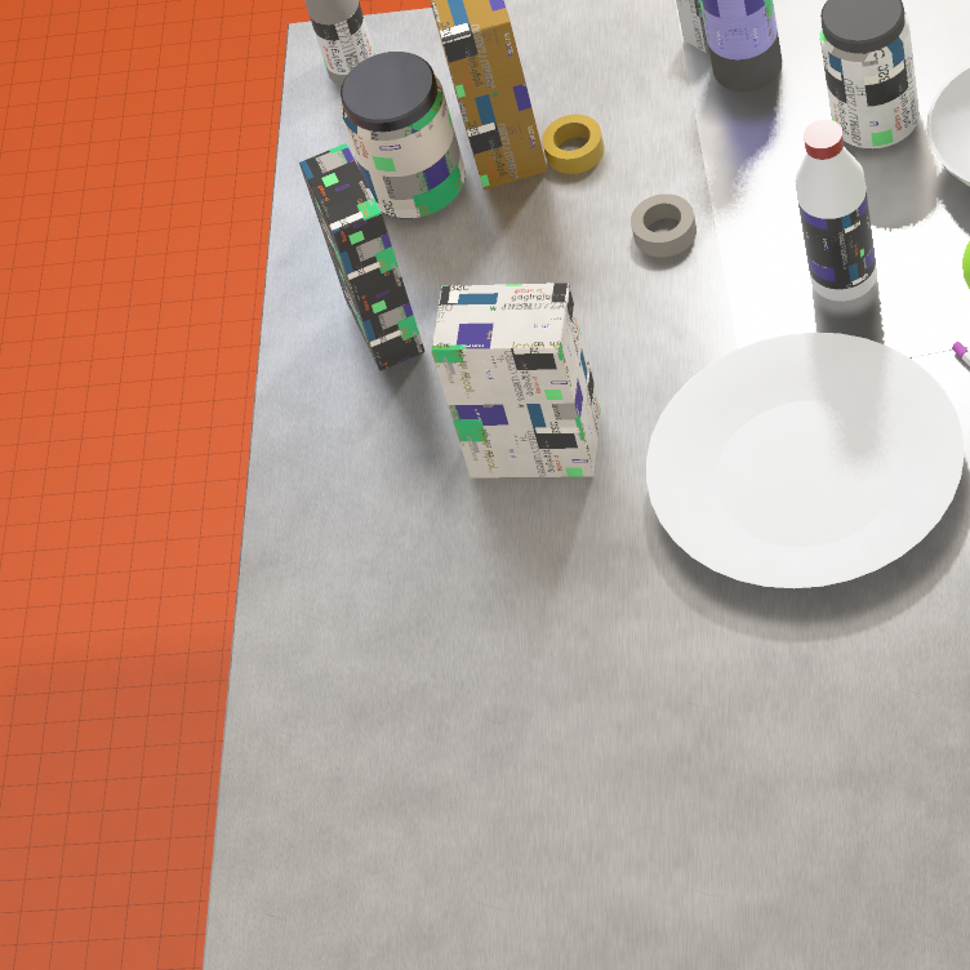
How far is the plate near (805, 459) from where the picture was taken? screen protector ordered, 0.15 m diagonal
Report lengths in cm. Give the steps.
Physical size ≈ 24.3 cm
Endpoints: (646, 460), (962, 460)
Size in pixels = 962 - 646 = 316 px
Focal length ≈ 3290 px
Depth = focal length × physical size / size in pixels = 3290 × 24.3 / 316 = 253.0 cm
